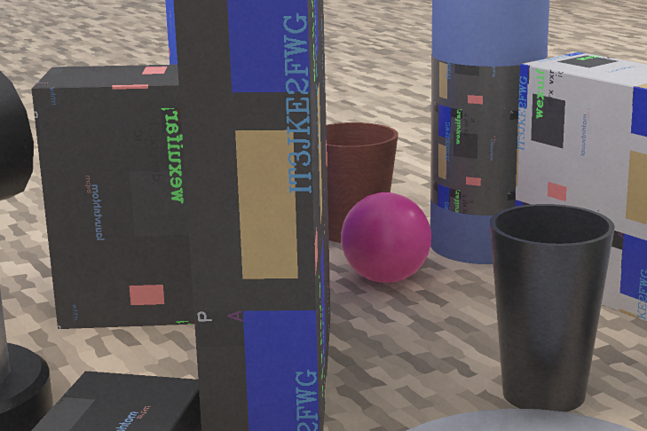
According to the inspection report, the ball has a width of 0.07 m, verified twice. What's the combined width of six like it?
0.42 m.
